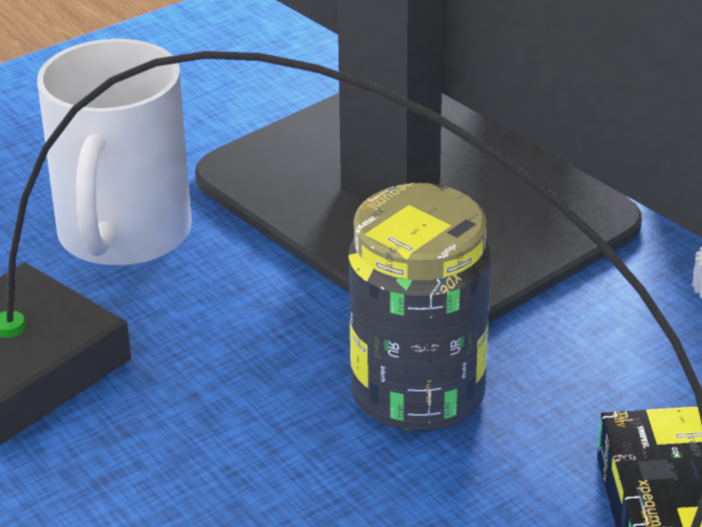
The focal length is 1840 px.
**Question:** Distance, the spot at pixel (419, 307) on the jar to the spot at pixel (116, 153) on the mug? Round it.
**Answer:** ~21 centimetres

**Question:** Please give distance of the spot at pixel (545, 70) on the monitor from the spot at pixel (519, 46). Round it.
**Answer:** ~2 centimetres

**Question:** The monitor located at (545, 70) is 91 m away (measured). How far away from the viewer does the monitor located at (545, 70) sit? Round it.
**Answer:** I think there's been a mix-up: it looks like 91 centimetres, not 91 m.

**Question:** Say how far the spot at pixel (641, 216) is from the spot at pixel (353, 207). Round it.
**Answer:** ~16 centimetres

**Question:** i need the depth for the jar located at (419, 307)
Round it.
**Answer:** ~84 centimetres

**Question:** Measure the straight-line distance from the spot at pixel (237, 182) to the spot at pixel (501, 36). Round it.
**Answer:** ~20 centimetres

